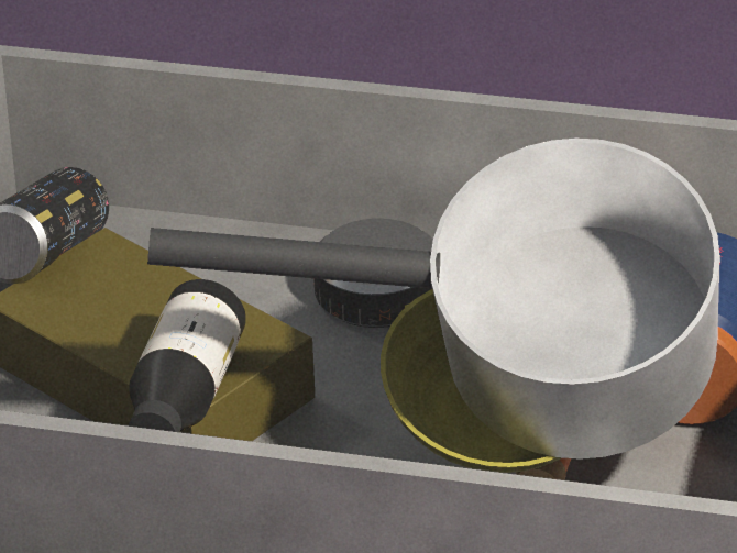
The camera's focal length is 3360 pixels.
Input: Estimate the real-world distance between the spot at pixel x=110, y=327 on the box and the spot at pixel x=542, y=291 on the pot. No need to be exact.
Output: 0.3 m
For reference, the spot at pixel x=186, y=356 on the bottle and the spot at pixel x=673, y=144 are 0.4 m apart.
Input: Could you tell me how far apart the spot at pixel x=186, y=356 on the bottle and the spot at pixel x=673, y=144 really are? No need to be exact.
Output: 0.4 m
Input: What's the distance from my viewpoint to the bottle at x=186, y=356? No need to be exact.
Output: 2.1 m
